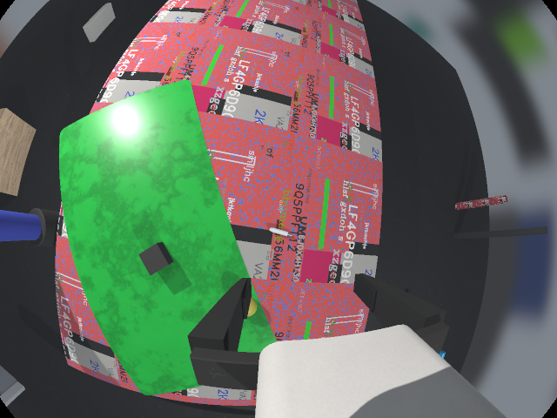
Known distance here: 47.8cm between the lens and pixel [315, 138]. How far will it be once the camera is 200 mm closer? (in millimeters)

278 mm

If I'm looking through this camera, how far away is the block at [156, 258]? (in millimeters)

315 mm

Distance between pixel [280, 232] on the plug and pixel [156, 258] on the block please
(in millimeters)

244 mm

